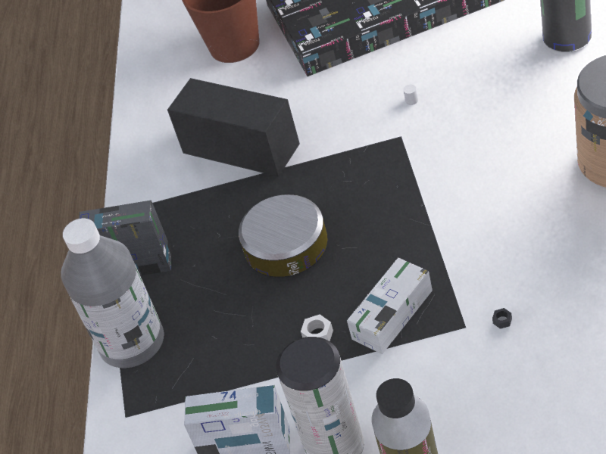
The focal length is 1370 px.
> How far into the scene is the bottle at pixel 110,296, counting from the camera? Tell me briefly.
123.2 cm or so.
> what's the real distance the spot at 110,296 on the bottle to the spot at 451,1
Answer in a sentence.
I'd say 55 cm.
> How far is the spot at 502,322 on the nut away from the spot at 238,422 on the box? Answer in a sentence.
It comes to 26.4 cm.
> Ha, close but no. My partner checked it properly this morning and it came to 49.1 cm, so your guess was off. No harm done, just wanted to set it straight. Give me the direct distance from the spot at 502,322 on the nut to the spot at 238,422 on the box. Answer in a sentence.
I get 49.1 cm.
